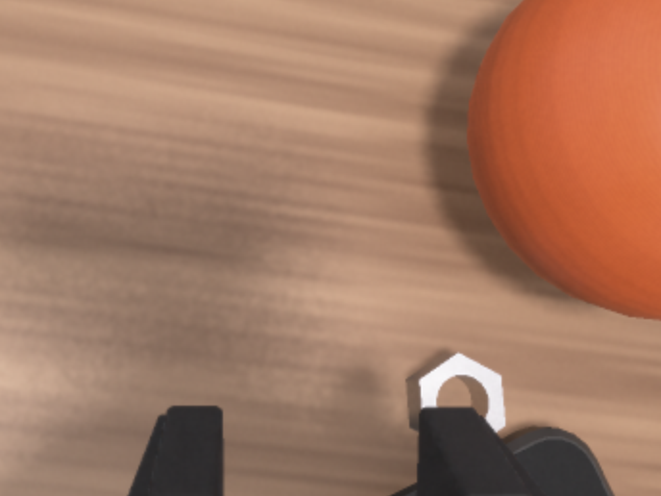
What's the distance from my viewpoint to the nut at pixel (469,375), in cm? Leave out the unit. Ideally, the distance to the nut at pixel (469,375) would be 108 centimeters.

17.2

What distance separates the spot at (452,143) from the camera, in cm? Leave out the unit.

18.7

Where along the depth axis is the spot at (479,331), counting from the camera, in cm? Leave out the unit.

18.3

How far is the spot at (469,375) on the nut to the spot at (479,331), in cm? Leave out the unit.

1.4

